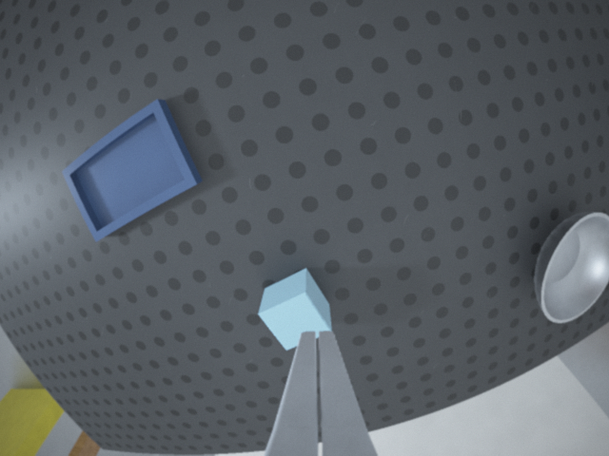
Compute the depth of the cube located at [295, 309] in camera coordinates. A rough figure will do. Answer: It's about 19 centimetres away.
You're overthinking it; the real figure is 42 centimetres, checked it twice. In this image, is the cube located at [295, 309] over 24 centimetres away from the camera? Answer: yes
